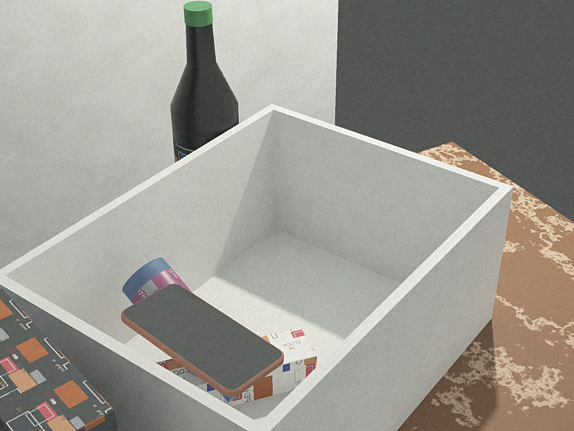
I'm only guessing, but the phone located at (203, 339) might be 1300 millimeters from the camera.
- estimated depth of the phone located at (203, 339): 751 millimeters.
